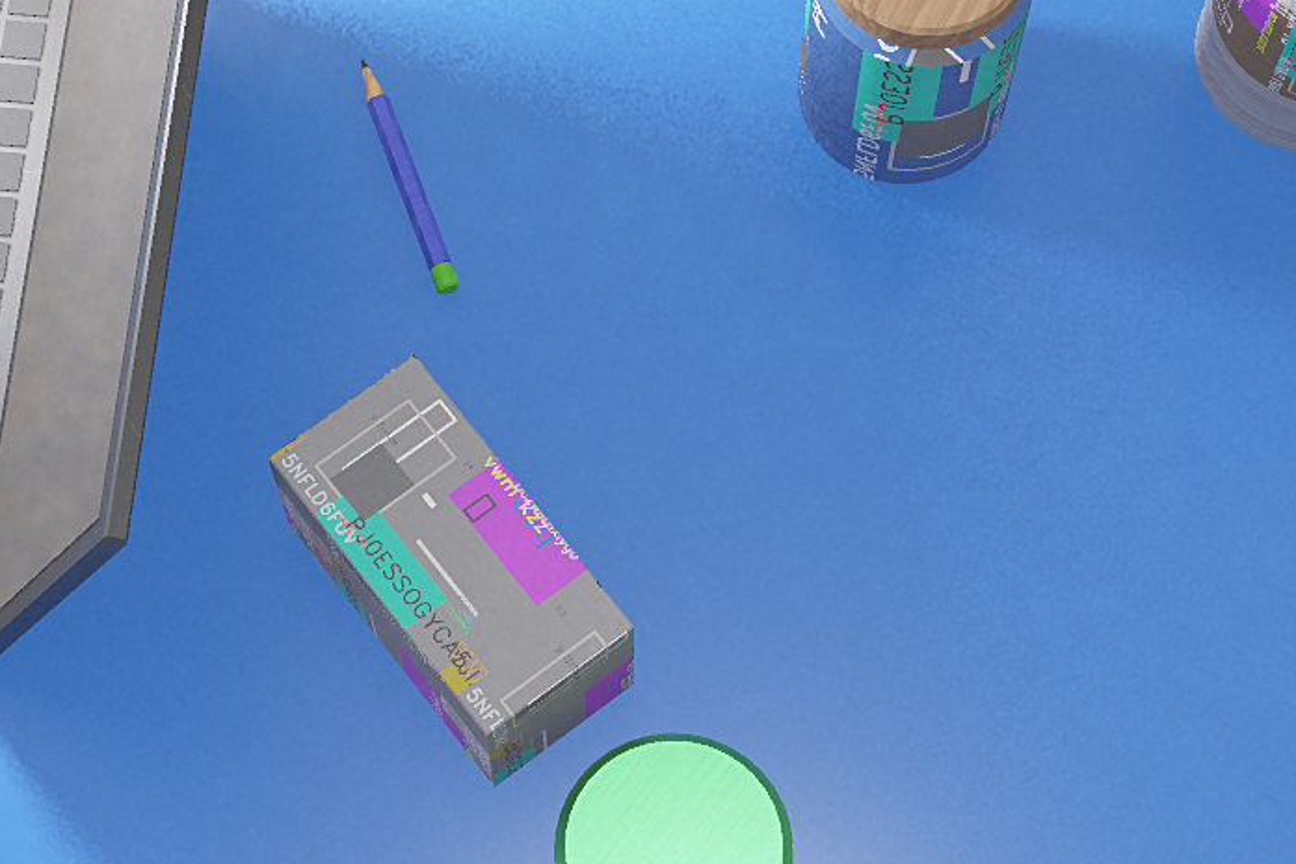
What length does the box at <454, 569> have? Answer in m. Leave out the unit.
0.144
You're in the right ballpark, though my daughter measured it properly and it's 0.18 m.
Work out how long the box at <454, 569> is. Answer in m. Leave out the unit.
0.18
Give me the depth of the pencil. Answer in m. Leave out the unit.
1.529
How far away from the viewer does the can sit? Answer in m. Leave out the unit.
1.388
